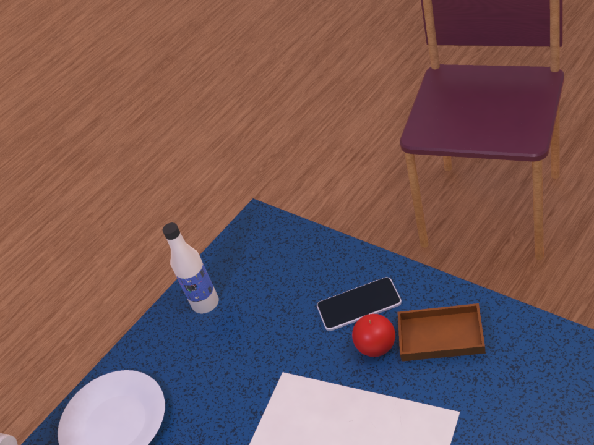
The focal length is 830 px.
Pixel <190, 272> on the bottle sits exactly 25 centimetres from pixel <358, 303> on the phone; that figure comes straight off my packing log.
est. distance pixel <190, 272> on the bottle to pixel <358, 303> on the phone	25 centimetres
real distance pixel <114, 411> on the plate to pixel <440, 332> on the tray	48 centimetres
